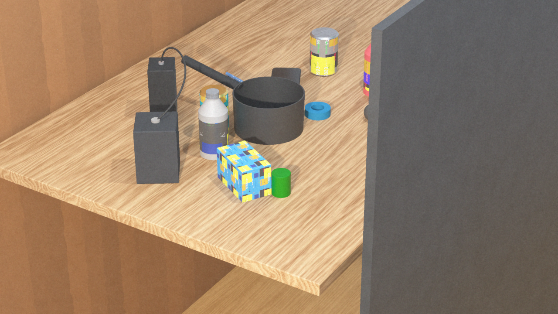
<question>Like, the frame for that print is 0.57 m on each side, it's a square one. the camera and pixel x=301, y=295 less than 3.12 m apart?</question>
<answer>No</answer>
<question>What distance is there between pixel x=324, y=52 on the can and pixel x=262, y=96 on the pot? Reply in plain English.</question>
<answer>I get 0.25 m.</answer>
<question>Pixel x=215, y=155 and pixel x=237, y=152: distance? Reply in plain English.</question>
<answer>It comes to 0.13 m.</answer>
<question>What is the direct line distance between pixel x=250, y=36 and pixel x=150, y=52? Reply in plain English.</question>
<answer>Around 0.29 m, point to point.</answer>
